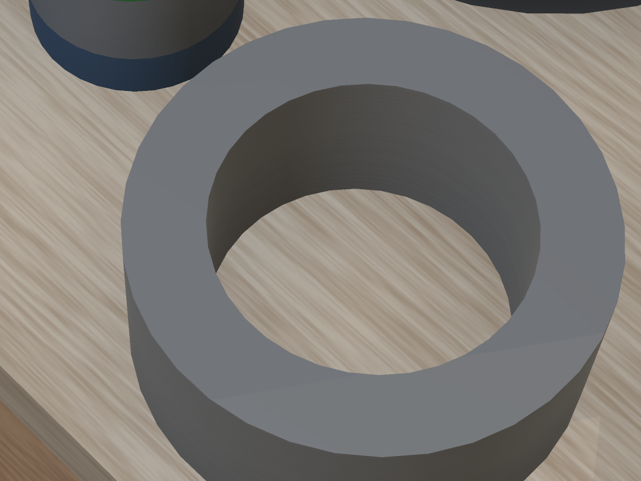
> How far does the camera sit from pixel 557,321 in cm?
43 cm
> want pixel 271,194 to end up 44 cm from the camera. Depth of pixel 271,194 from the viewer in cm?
48 cm
